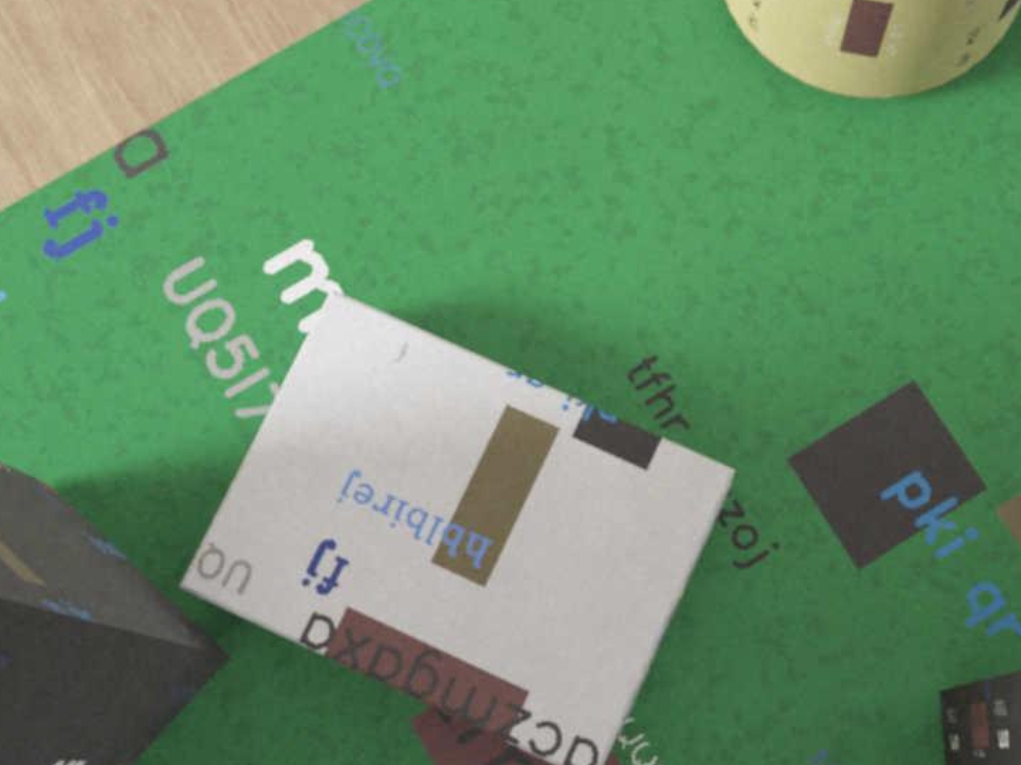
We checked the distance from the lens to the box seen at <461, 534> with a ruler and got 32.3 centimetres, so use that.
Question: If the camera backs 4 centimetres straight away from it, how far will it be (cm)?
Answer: 36.3 centimetres

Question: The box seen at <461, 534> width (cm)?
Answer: 8.3 centimetres

